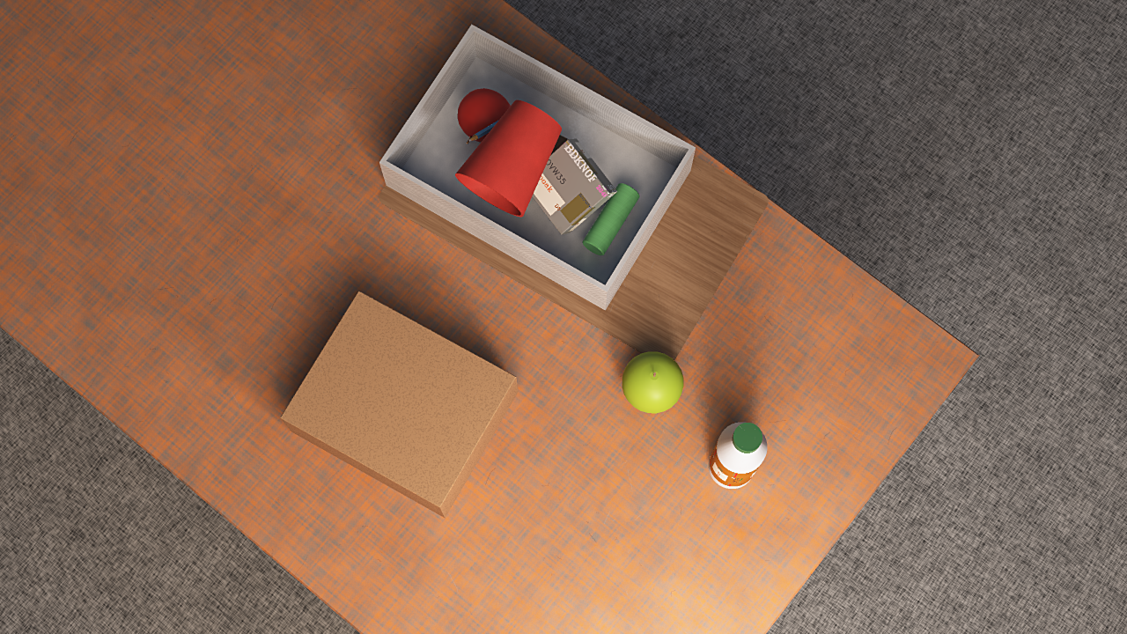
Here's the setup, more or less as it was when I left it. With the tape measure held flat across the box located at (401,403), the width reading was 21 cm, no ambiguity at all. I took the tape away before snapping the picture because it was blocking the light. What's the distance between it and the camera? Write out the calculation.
Actual size = 21.0 cm, as given
Endpoints: (318, 356), (484, 449)
Size in pixels = √((484 - 318)² + (449 - 356)²) = 190 px
Focal length ≈ 1600 px
Distance from the camera = focal length · actual size / size in pixels = 1600 · 21.0 / 190 = 176.8 cm
